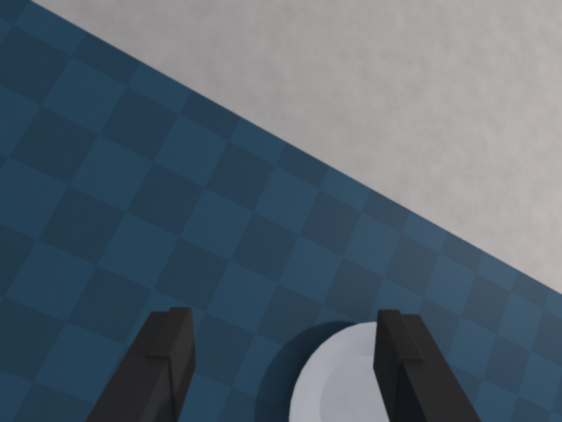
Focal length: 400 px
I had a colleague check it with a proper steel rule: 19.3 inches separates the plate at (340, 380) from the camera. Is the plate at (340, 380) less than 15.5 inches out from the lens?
no
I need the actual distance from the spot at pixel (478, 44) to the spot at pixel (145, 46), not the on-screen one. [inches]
Straight line: 56.2 inches.
